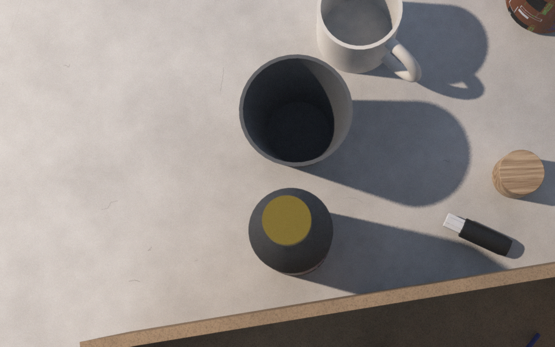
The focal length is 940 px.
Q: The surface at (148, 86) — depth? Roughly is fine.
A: The depth of the surface at (148, 86) is 0.82 meters.
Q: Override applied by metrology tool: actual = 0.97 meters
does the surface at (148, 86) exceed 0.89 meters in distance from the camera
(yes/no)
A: yes
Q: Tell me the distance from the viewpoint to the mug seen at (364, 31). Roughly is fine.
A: The depth of the mug seen at (364, 31) is 0.96 meters.
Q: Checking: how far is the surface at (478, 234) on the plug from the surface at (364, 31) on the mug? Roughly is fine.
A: A string stretched from the surface at (478, 234) on the plug to the surface at (364, 31) on the mug would measure 0.24 meters.
